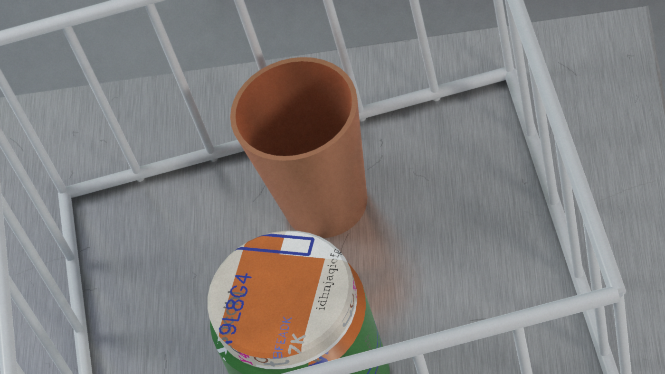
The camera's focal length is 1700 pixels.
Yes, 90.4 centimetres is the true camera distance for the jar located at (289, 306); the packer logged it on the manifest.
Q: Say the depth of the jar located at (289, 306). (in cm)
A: 90.4 centimetres
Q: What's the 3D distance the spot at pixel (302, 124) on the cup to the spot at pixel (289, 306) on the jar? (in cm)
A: 18.1 centimetres
